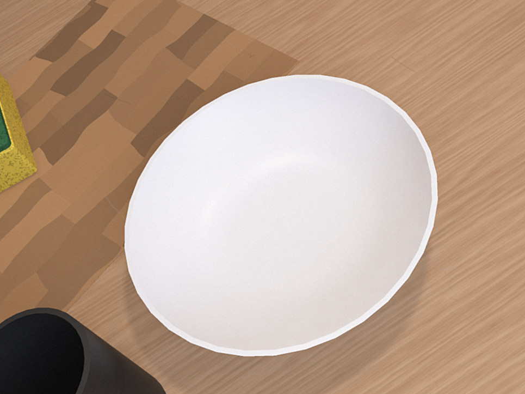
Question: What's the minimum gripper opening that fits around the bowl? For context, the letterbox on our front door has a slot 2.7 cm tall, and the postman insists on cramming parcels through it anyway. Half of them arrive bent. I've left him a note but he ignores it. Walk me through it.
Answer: Distance from the camera ~ 40.7 cm
Opposite edges: (140, 296), (422, 134)
Apparent size = sqrt((422 - 140)**2 + (296 - 134)**2) = 325 px
Focal length ~ 720 px
Physical size = distance from the camera * apparent size / focal length = 40.7 * 325 / 720 = 18.4 cm
